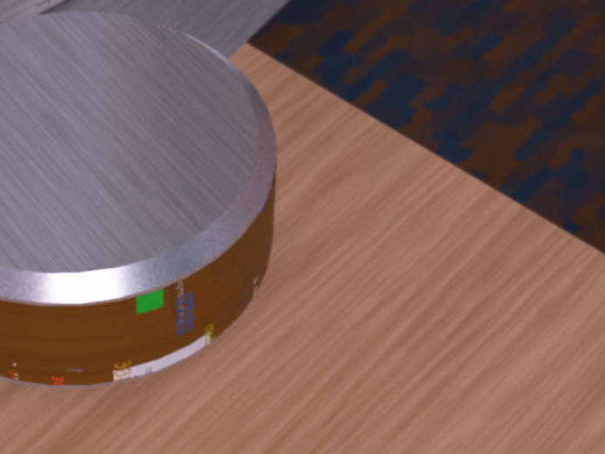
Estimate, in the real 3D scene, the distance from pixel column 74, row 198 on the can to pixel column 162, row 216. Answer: Looks like 18 millimetres.
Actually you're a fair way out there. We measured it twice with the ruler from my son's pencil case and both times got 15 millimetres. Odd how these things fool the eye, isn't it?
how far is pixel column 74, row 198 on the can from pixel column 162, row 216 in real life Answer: 15 millimetres
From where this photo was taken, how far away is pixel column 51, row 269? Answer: Depth: 266 millimetres.
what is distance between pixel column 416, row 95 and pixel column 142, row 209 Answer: It comes to 1100 millimetres.
